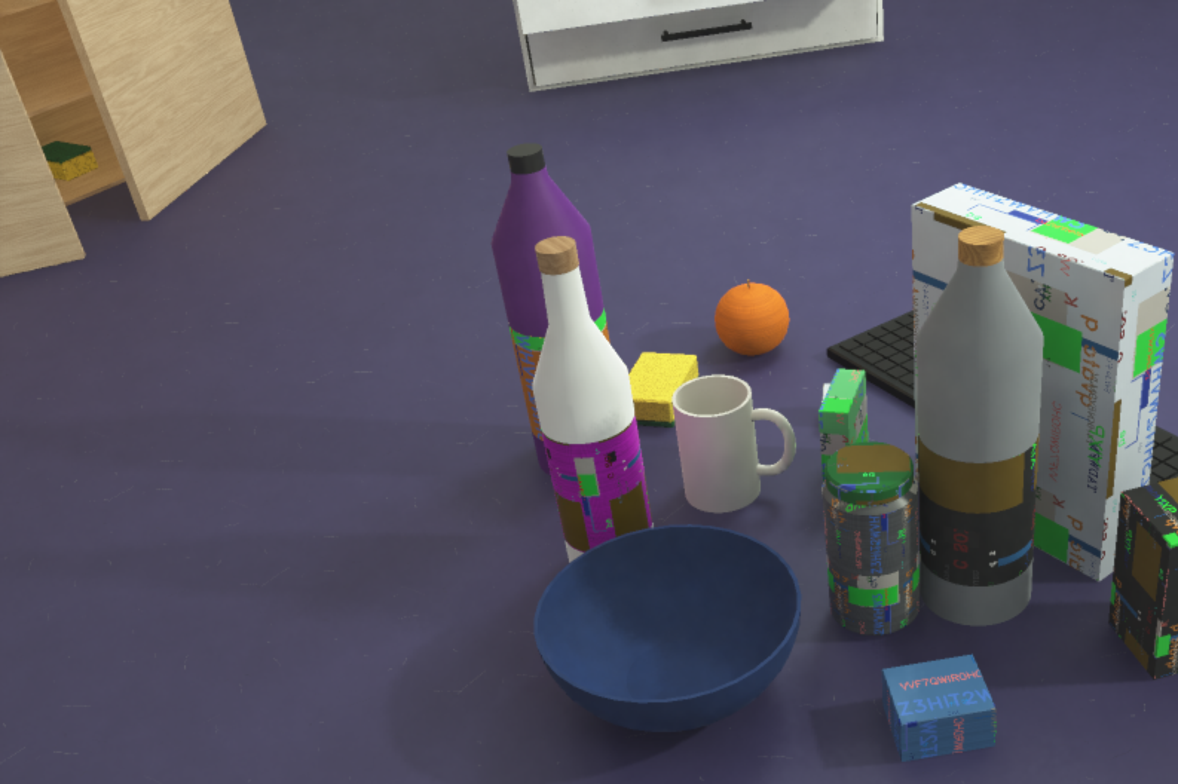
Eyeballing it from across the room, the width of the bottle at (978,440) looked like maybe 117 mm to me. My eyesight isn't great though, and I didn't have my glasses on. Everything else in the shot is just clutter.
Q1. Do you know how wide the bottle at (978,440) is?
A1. 85 mm.

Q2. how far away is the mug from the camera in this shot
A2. 1131 mm.

